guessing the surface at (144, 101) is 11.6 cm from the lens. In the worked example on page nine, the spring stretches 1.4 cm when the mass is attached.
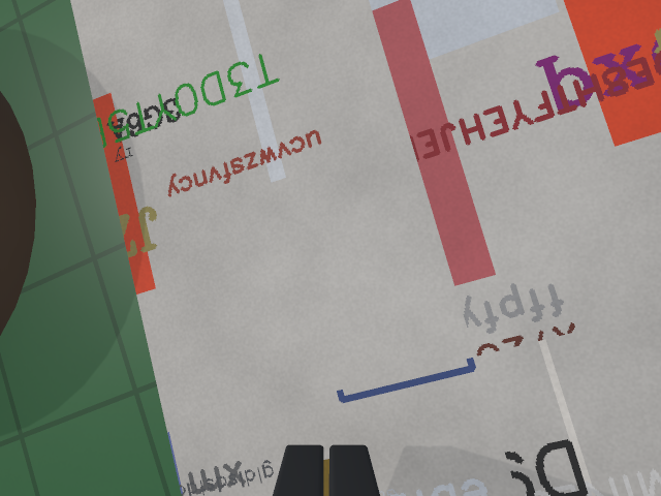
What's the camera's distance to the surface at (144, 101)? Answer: The surface at (144, 101) has a depth from the camera of 14.3 cm.
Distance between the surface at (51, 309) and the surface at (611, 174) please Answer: The segment joining the surface at (51, 309) and the surface at (611, 174) has a length of 13.9 cm.
